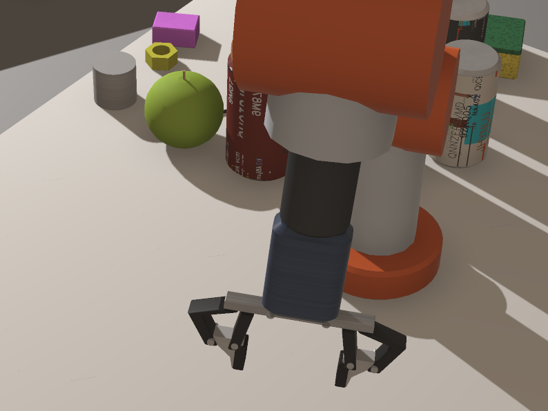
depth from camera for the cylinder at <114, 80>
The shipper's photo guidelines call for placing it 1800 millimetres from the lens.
About 1532 millimetres from the camera.
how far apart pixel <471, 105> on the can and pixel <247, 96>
Just about 230 millimetres.
